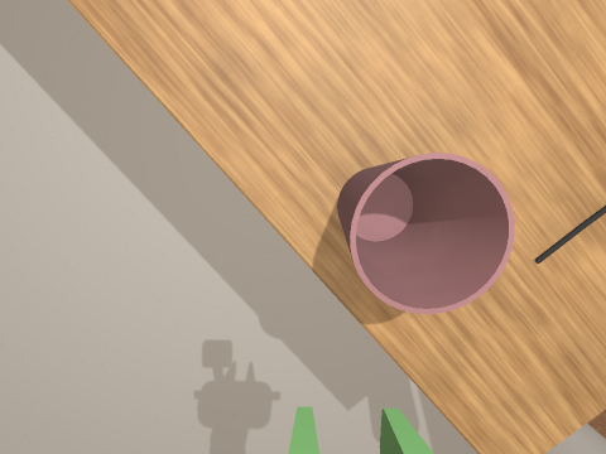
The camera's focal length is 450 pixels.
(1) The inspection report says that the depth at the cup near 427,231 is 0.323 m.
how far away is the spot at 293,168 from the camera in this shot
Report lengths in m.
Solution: 0.34
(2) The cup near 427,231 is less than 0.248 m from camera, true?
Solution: no
